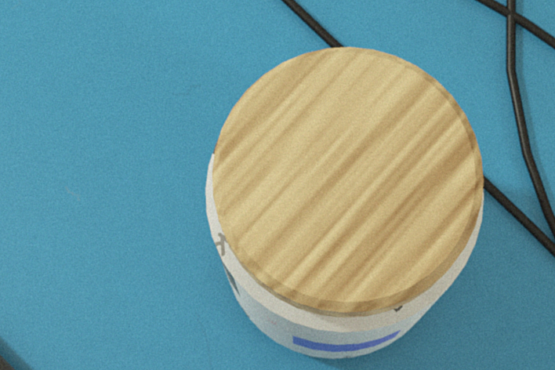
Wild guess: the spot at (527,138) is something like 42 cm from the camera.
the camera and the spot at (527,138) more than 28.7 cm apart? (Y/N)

Y

